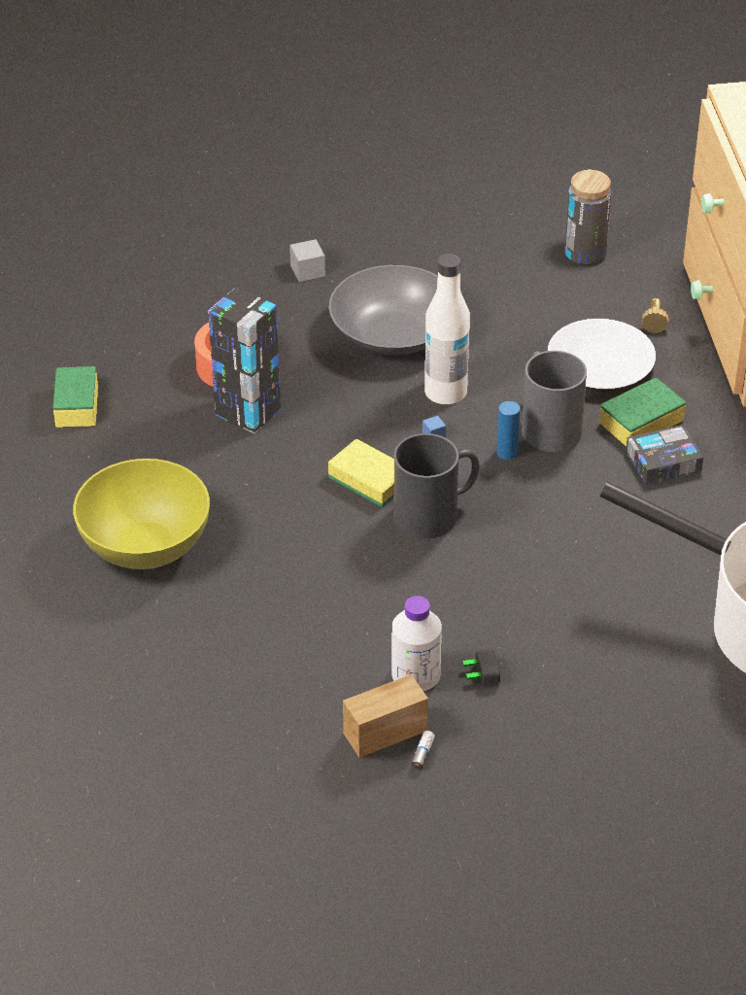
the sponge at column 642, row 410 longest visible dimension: 0.4 feet
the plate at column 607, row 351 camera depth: 10.7 feet
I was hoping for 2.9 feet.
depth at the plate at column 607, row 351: 10.7 feet
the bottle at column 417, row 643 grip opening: 0.2 feet
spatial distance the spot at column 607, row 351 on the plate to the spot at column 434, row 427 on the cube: 1 foot
